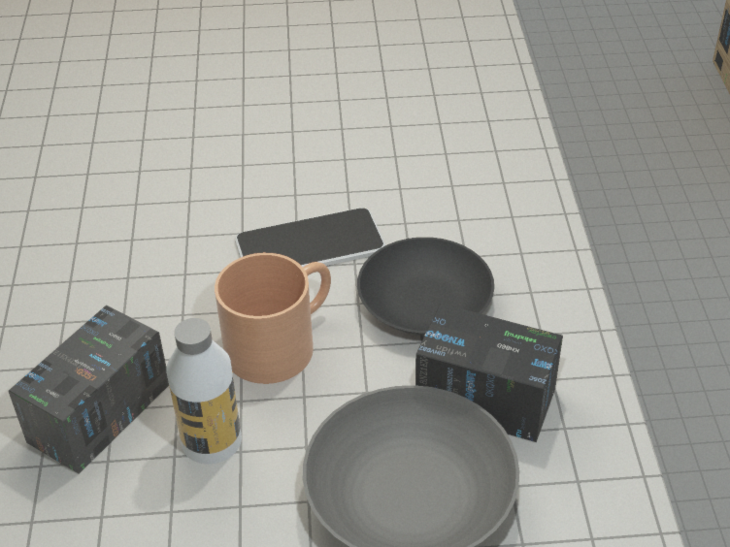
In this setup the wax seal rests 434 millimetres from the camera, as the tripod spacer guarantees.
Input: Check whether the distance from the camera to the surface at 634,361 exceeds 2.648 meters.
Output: No.
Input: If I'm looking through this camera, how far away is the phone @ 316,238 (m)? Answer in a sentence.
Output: Along the camera's viewing axis, the phone @ 316,238 is 1.251 meters out.
